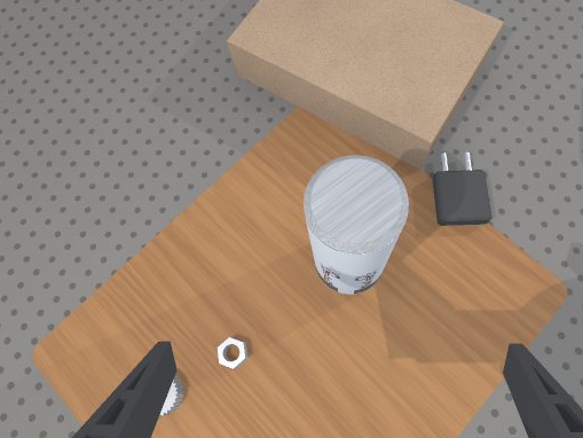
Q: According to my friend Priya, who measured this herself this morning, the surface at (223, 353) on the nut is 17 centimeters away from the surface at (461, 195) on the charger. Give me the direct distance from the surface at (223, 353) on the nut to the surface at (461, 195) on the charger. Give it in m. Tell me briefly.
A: 0.17 m, going by the figure you gave.
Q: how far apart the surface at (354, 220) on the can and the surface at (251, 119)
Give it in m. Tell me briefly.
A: I get 0.167 m.
